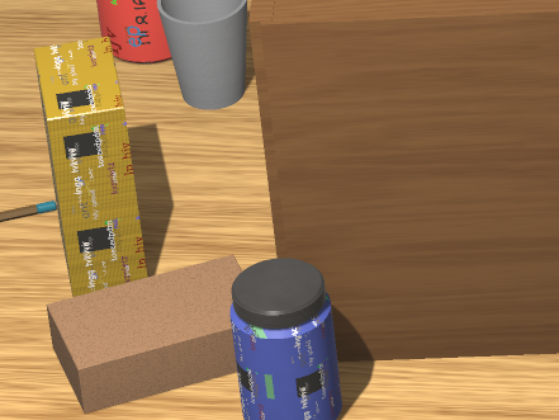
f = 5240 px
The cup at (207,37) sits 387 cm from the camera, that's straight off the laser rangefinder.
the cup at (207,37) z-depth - 387 cm.
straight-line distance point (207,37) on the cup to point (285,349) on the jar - 40 cm.
